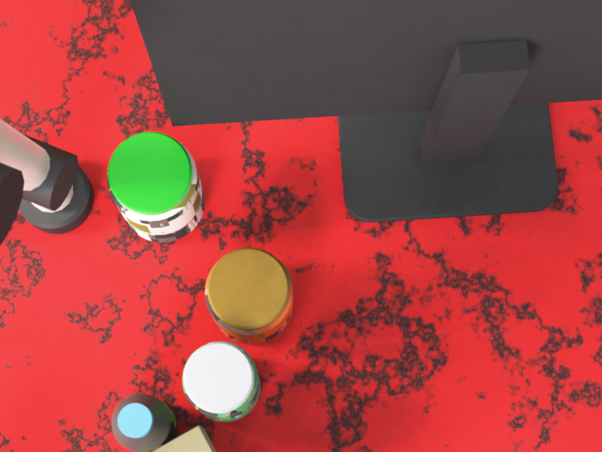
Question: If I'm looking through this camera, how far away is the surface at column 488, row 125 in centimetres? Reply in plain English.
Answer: About 104 centimetres from the camera.

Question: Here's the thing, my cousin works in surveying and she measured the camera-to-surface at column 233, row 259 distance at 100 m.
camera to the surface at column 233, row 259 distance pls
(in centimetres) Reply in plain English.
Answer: Roughly 105 centimetres. The 100 m figure must have the wrong number or unit.

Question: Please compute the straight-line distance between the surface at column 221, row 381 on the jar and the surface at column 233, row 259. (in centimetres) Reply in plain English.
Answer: 11.6 centimetres

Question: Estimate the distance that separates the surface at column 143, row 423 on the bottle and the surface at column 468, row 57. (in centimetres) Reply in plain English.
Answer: Estimated: 41.9 centimetres.

